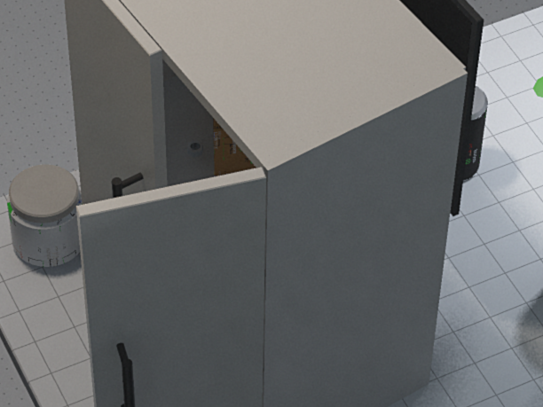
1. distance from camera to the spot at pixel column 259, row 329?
~7 ft
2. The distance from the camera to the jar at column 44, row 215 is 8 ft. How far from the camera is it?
8 ft
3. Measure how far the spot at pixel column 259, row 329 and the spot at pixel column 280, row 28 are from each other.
~1 ft
